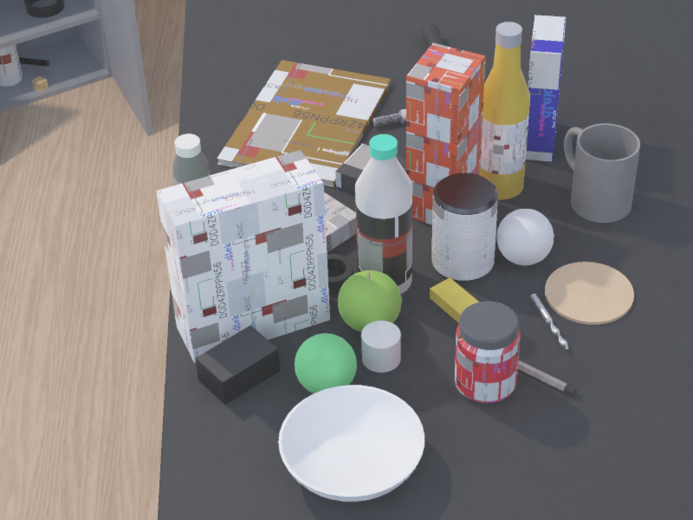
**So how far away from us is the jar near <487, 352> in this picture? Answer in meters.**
1.45 meters.

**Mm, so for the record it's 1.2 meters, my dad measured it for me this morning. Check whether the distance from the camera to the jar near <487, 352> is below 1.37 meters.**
Yes.

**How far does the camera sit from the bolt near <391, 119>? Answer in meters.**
1.55 meters.

